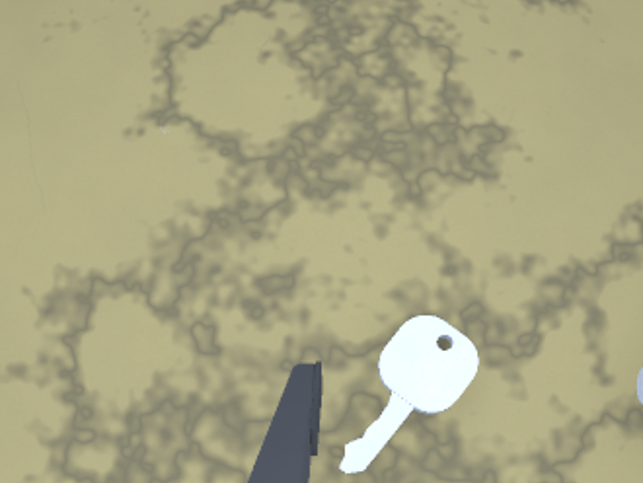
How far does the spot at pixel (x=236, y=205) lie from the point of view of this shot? around 0.189 metres
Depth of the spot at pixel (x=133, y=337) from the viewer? around 0.176 metres
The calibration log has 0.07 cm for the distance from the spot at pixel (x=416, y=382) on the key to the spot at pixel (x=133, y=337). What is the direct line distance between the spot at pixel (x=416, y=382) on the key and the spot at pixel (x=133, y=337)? 0.07 cm can't be right. It looks like about 0.07 metres.
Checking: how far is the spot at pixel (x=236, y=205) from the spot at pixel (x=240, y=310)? around 0.029 metres
